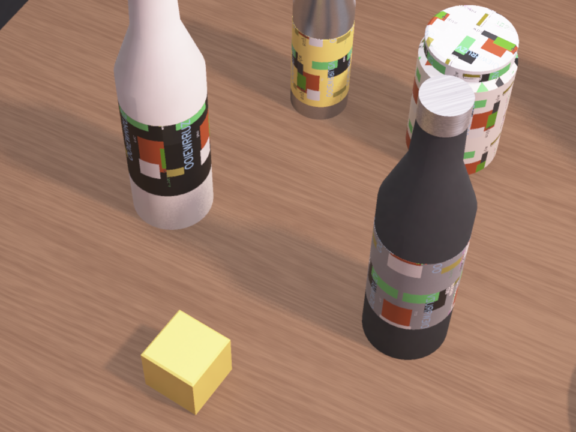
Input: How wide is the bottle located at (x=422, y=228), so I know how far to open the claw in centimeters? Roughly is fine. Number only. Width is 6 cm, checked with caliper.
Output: 6
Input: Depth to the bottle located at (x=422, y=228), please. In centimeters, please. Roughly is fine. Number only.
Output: 69
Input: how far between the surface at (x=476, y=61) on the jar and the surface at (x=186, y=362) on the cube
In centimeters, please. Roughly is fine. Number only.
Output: 29
